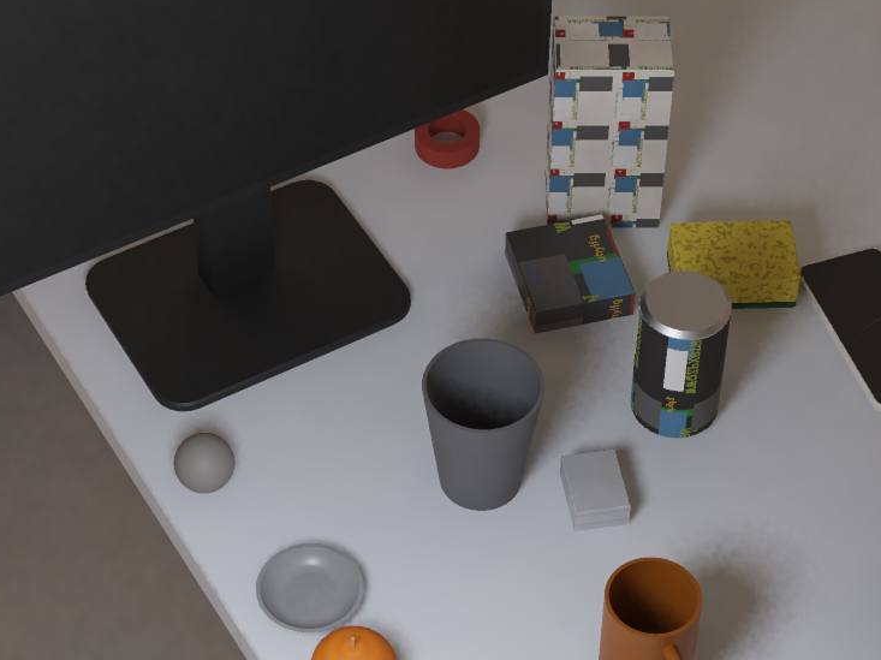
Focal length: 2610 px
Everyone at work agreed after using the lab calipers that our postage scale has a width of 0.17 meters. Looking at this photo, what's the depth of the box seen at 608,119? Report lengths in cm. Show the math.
Real span ≈ 9.4 cm
Endpoints: (548, 117), (669, 123)
Apparent span = sqrt((669 - 548)^2 + (123 - 117)^2) = 121 px
Distance from the camera = focal length * real span / apparent span = 2610 * 9.4 / 121 = 202.8 cm
